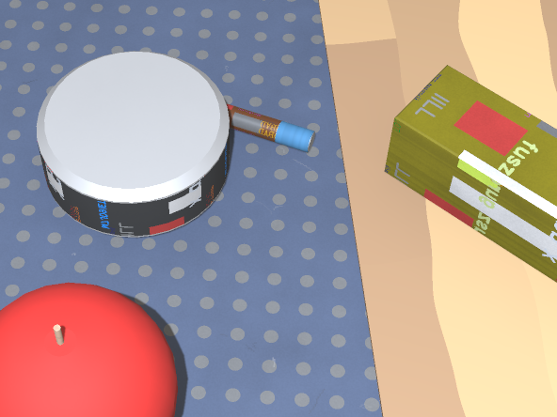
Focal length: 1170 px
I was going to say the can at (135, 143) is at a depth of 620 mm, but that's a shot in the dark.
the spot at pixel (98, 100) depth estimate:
516 mm
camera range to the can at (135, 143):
503 mm
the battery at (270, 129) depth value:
543 mm
